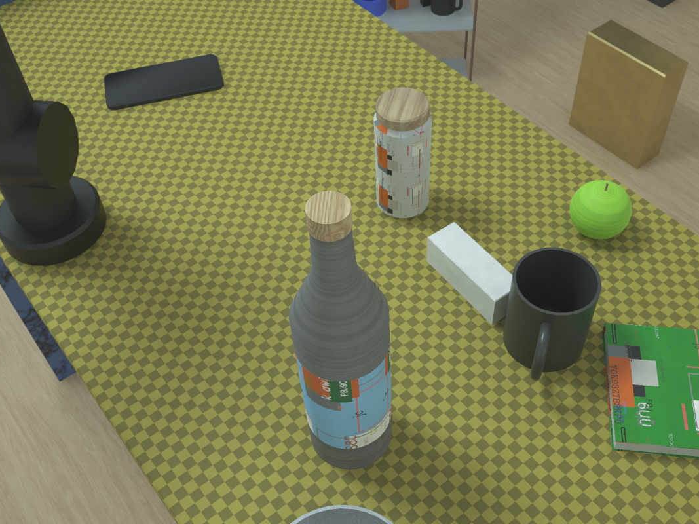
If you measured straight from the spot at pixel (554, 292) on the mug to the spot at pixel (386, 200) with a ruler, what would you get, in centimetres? 21.4
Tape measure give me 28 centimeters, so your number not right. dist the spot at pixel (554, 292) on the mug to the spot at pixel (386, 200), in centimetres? 28
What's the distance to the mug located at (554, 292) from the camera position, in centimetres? 105.7
